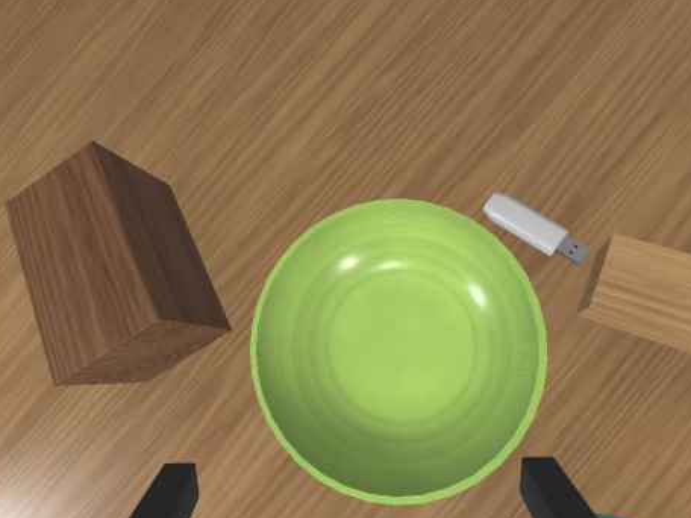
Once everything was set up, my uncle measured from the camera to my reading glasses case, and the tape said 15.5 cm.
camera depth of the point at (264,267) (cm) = 26.6
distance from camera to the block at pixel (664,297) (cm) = 18
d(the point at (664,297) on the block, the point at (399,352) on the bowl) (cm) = 11.3
